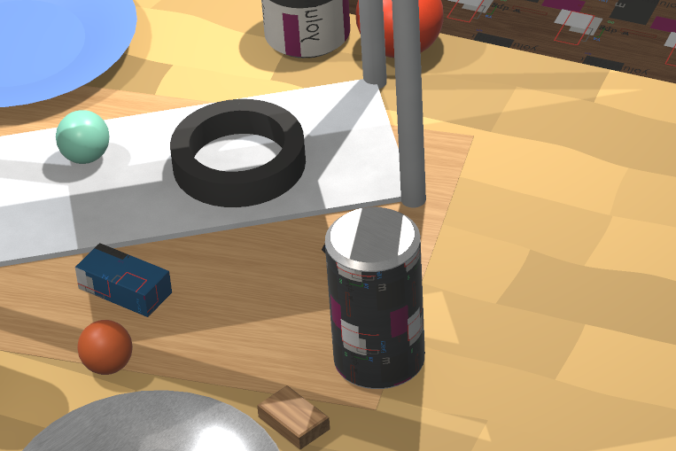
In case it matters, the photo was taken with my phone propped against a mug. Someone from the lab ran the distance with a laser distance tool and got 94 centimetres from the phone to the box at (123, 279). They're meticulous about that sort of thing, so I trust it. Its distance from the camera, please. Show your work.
Distance = 94.0 cm (your figure)
Answer: 94.0 cm
